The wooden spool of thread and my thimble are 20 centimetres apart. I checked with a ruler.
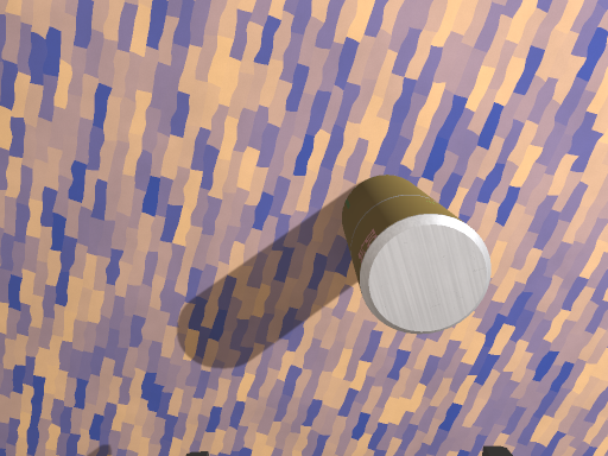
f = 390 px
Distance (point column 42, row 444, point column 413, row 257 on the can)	41.4 centimetres
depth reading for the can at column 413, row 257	19.1 centimetres
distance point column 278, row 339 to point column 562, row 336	24.7 centimetres
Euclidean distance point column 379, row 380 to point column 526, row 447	16.4 centimetres
